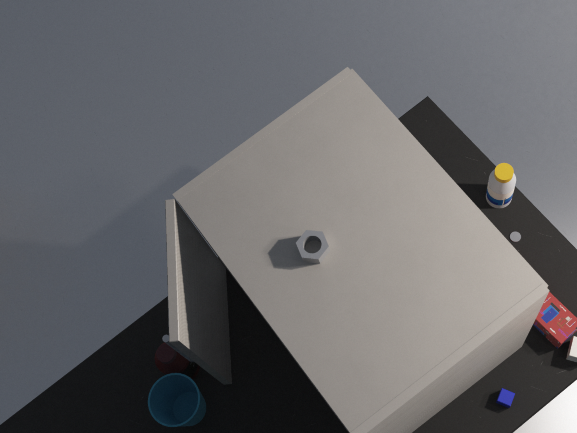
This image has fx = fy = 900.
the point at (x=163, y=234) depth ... 236.3 centimetres.
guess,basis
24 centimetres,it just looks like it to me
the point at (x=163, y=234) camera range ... 236.3 centimetres.
